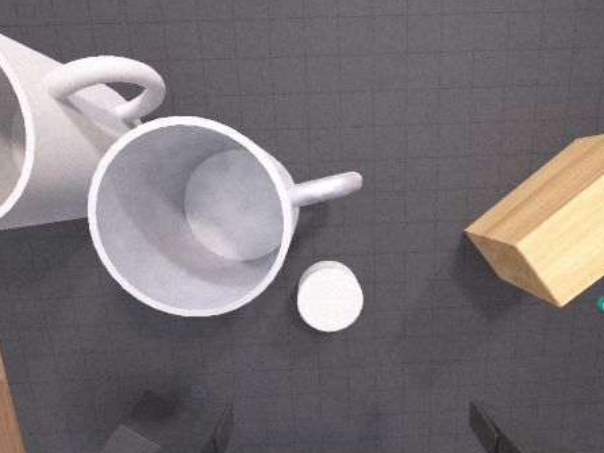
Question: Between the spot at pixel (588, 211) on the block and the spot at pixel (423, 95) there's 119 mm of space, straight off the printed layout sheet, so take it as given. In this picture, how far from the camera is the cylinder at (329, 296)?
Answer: 219 mm.

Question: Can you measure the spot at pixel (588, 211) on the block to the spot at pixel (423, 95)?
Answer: 119 mm.

